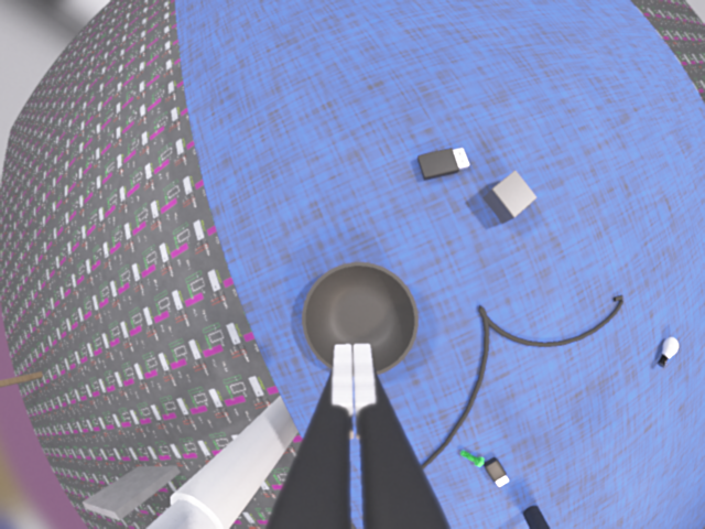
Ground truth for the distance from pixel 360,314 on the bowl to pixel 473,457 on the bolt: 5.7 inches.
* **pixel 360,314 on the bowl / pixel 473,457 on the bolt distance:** 5.7 inches
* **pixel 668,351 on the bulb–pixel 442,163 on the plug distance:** 10.6 inches
